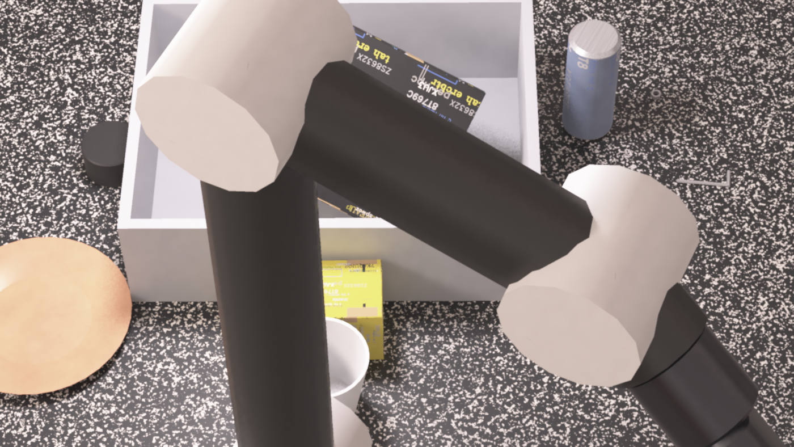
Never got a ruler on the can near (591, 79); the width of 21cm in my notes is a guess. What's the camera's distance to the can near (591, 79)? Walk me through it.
Real size: about 5.2 cm
Edges: (565, 77), (616, 82)
Size in the image = sqrt((616 - 565)^2 + (82 - 77)^2) = 51 px
Focal length: about 2000 px
Distance from the camera = focal length * real size / size in the image = 2000 * 5.2 / 51 = 203.9 cm
